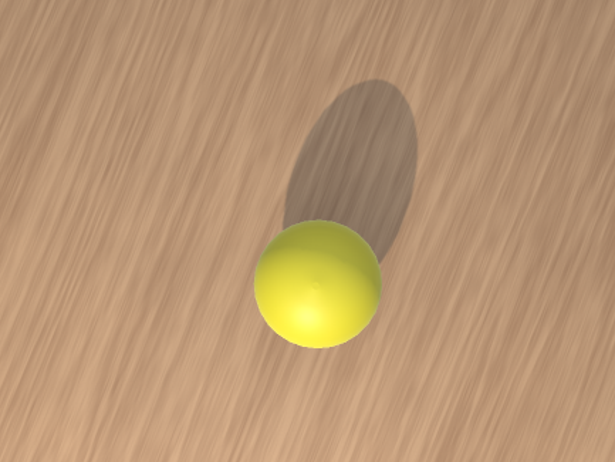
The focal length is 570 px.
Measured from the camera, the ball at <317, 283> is 20.9cm away.
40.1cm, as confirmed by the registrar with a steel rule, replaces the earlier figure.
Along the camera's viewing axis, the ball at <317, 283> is 40.1cm out.
